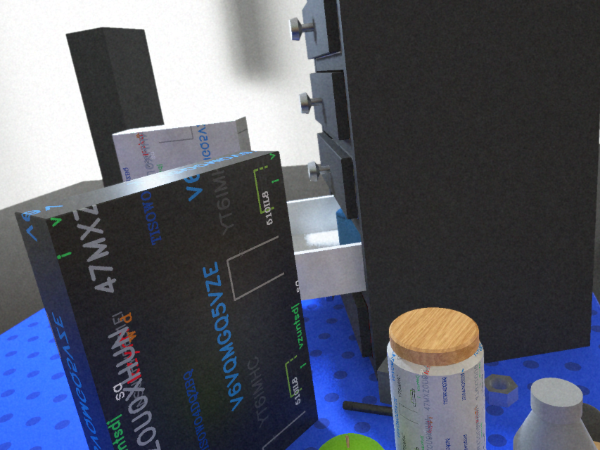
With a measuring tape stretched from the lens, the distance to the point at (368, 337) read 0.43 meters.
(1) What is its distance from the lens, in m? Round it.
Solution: 0.43 meters.
